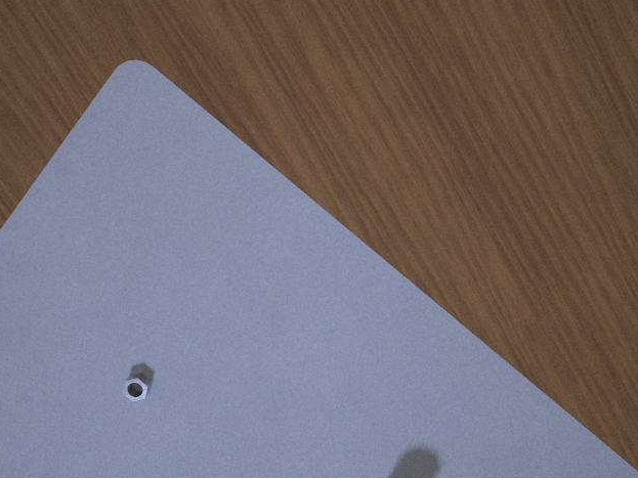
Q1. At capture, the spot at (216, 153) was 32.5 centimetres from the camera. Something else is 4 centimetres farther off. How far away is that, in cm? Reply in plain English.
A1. It works out to 36.5 centimetres.

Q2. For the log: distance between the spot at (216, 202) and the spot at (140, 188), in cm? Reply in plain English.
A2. I get 5 centimetres.

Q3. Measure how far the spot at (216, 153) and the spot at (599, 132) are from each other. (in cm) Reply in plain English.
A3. 24.1 centimetres

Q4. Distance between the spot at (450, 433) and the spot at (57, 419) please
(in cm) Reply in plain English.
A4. It comes to 28.1 centimetres.

